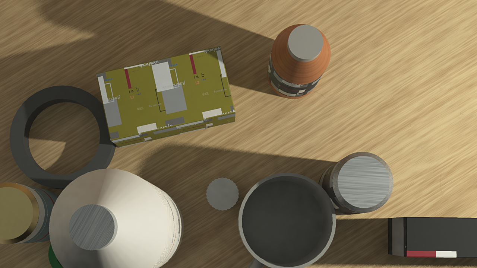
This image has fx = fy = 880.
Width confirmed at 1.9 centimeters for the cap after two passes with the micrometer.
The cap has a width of 1.9 centimeters.
